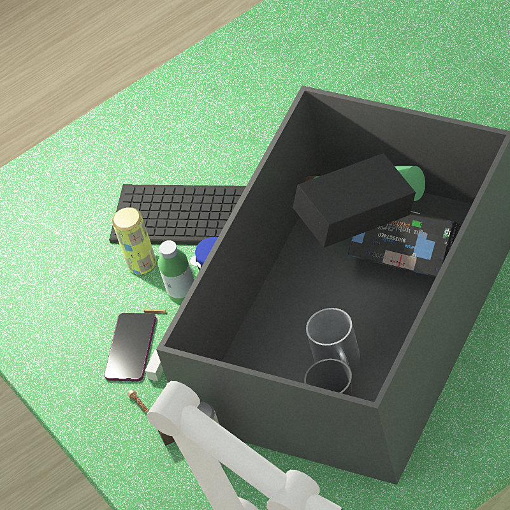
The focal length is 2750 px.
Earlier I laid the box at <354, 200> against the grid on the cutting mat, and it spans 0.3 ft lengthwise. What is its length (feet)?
0.3
